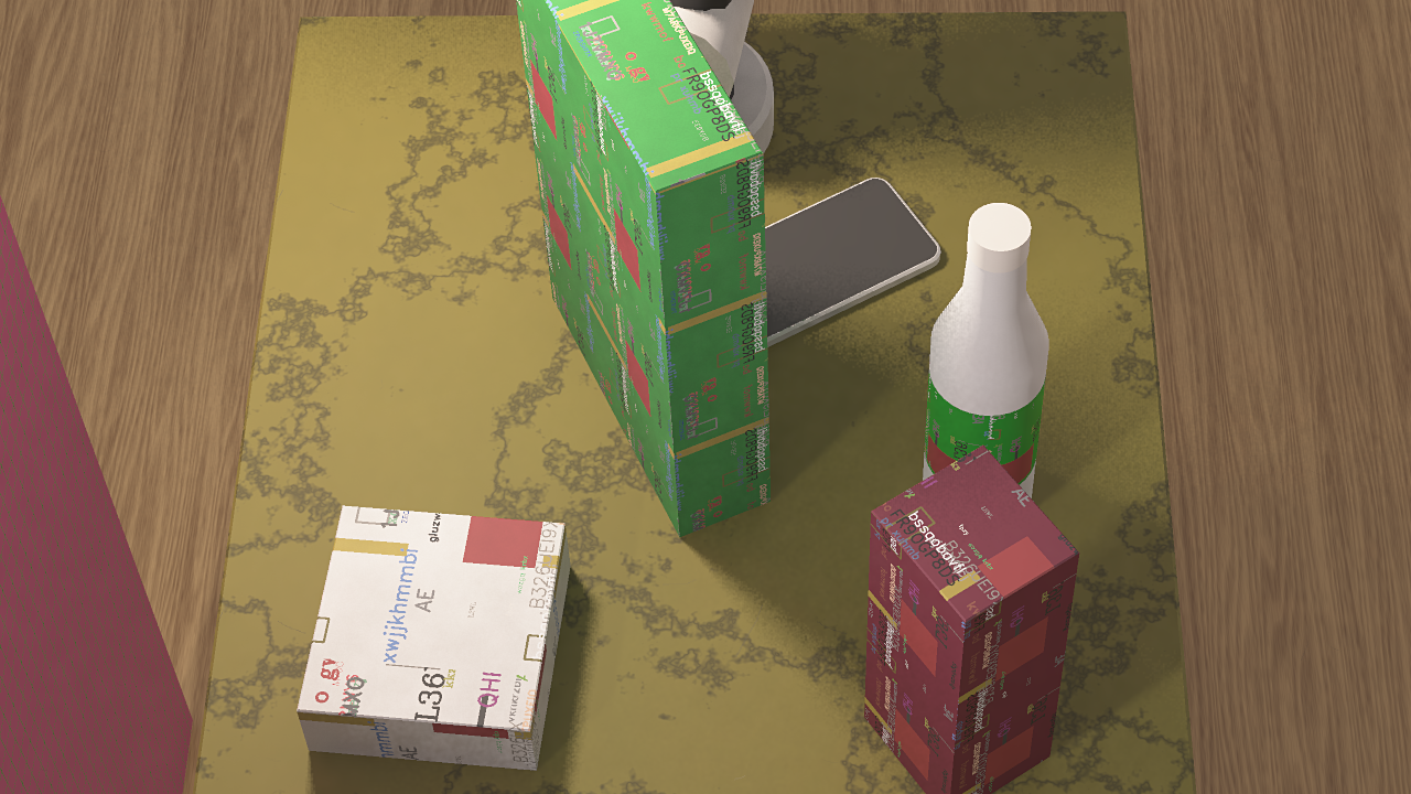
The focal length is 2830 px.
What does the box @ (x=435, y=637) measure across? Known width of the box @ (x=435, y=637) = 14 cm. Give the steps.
Physical span = 14.0 cm (from the question)
So the width is 14.0 cm.
